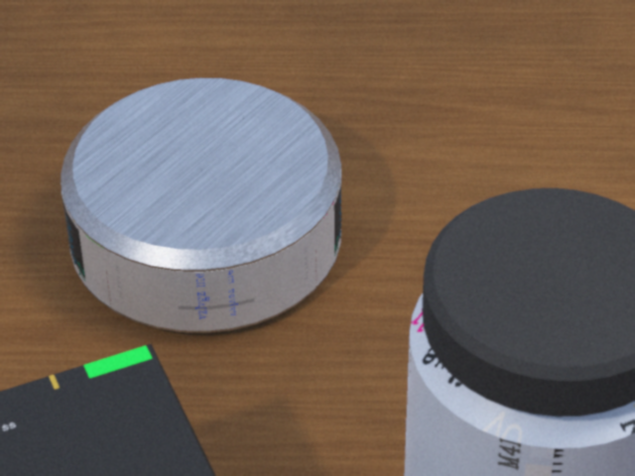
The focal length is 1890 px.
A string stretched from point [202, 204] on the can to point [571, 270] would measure 18.6 centimetres.
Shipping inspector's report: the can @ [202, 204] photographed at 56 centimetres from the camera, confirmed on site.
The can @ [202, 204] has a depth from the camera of 56 centimetres.
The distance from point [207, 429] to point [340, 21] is 19.3 centimetres.
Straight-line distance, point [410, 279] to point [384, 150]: 6 centimetres.
